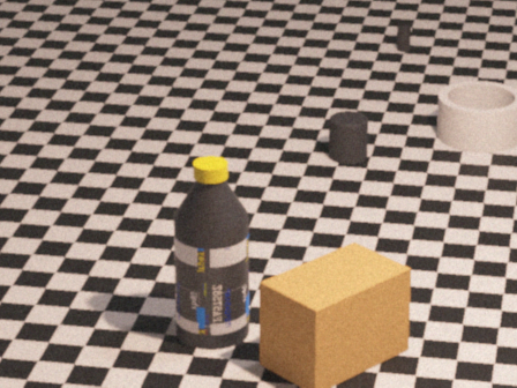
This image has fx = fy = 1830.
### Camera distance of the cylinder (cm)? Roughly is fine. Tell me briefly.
Maybe 199 centimetres.

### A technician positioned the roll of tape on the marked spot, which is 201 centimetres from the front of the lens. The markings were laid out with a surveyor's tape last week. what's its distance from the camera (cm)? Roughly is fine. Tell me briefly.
The depth is 201 centimetres.

